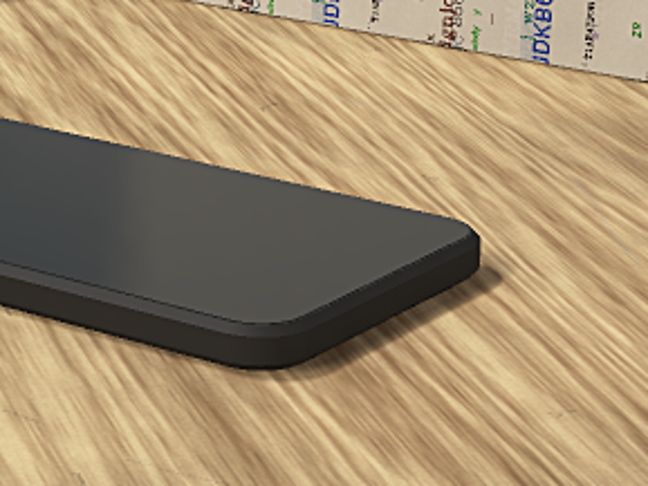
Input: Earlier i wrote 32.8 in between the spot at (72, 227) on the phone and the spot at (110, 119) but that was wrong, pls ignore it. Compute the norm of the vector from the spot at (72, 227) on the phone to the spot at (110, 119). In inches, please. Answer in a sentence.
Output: A straight line from the spot at (72, 227) on the phone to the spot at (110, 119) would be 3.8 in long.
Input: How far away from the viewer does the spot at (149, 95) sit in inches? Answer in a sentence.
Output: The range from the camera to the spot at (149, 95) is 25.6 in.
